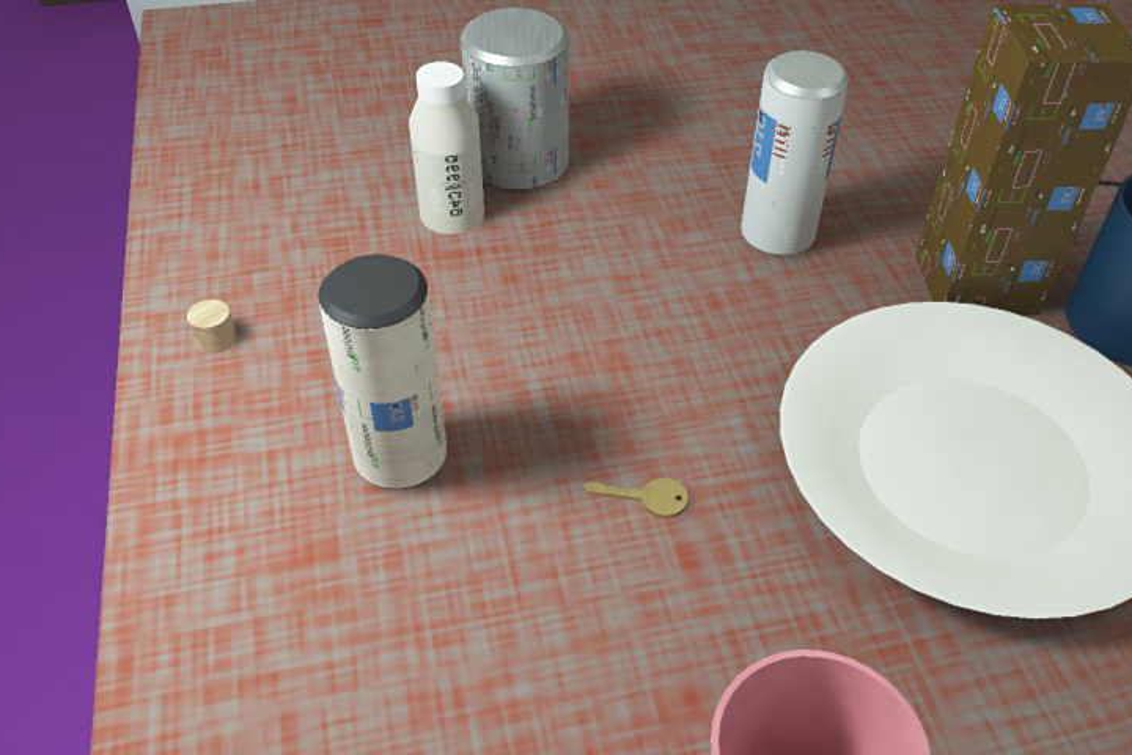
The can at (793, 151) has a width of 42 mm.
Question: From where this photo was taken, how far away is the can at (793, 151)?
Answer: That's 582 mm.

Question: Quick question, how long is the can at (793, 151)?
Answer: It's 114 mm long.

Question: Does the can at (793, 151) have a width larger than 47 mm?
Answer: Nope.

